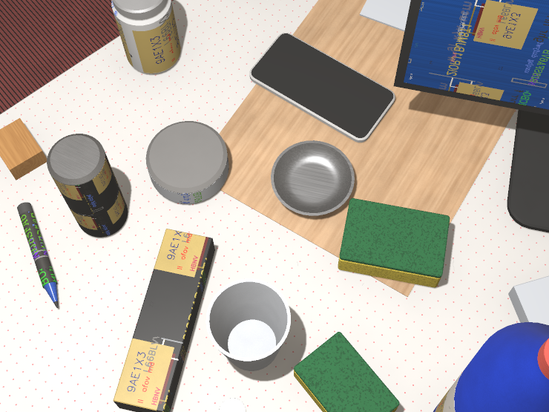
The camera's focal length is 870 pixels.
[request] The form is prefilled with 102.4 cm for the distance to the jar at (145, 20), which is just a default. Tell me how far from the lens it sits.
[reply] 89.7 cm.
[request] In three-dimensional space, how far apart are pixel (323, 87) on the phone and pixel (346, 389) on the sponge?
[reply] 34.1 cm.
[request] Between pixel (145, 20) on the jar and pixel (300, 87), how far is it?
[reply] 18.7 cm.
